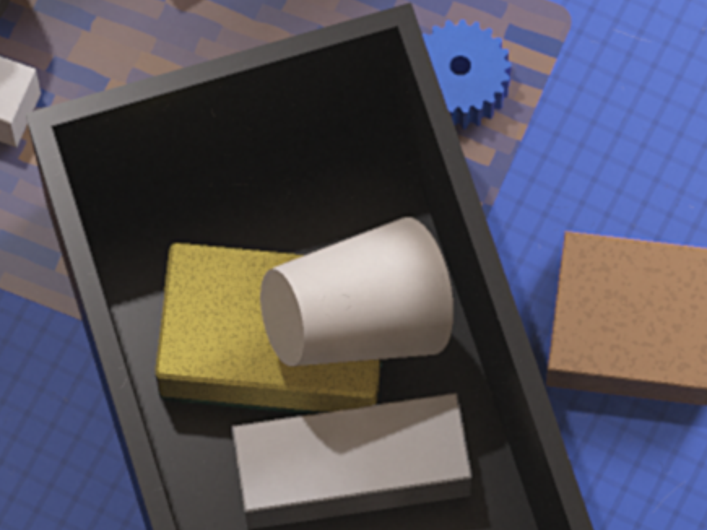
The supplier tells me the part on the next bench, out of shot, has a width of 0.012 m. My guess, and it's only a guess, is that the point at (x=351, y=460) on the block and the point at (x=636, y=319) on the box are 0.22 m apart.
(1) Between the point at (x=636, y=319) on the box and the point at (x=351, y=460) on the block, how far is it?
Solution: Somewhere around 0.16 m.
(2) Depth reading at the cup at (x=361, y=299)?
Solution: It's roughly 1.86 m from the lens.
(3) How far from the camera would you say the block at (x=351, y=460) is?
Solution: Close to 1.9 m.
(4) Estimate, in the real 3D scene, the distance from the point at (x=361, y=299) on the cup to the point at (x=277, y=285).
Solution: That's roughly 0.04 m.
